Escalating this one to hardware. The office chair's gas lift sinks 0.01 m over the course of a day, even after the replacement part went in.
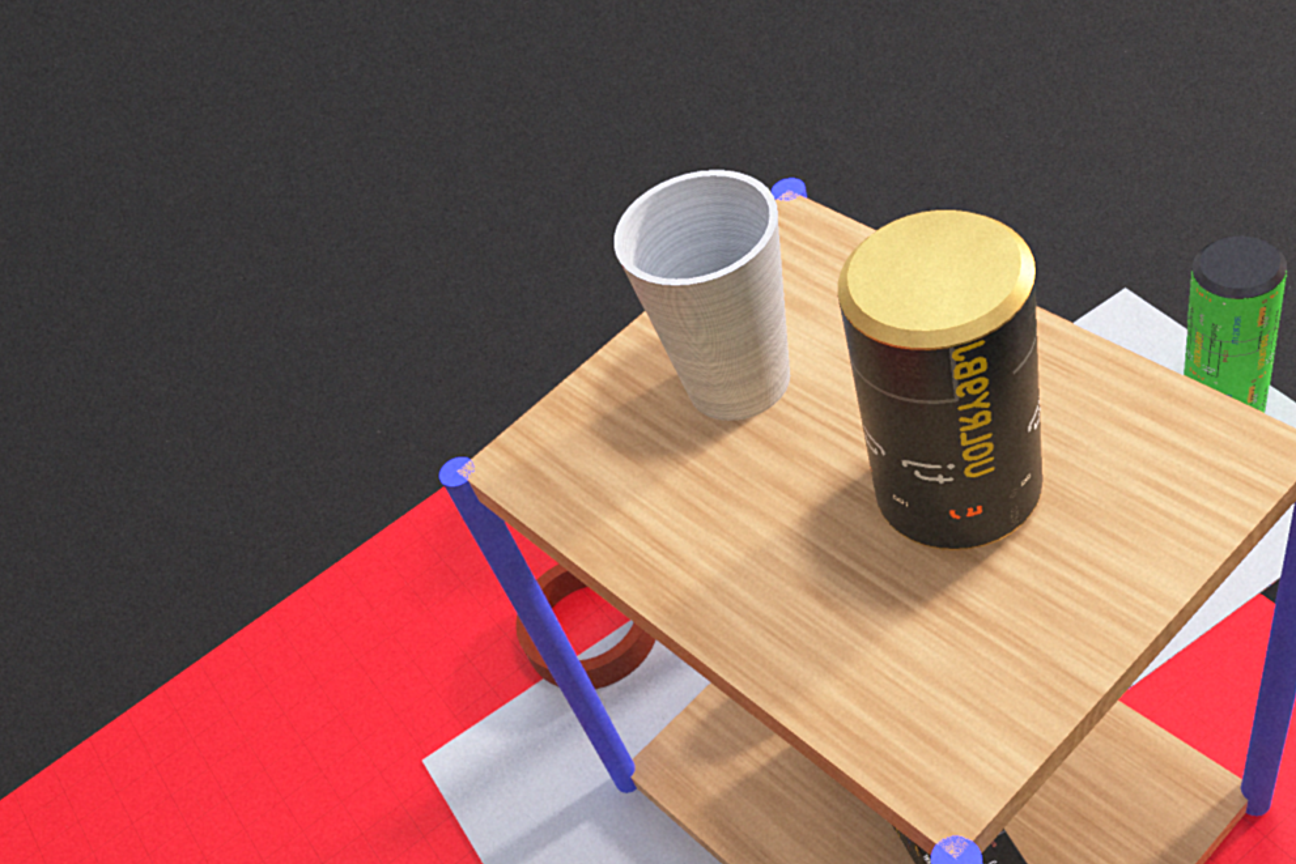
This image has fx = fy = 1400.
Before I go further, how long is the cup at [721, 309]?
0.103 m
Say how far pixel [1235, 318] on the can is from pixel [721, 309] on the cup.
0.433 m
